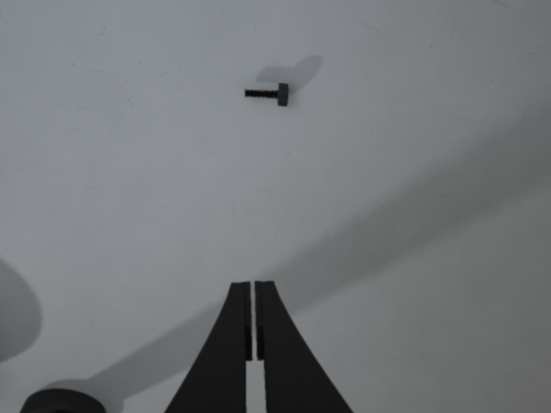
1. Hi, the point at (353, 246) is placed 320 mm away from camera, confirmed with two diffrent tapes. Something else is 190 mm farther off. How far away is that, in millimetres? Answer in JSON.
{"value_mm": 510}
